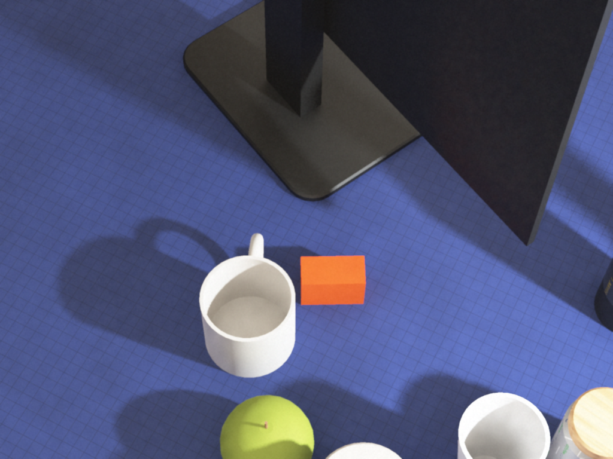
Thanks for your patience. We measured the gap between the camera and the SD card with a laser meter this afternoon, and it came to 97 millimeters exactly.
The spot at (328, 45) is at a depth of 1304 millimeters.
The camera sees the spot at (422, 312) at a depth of 1175 millimeters.
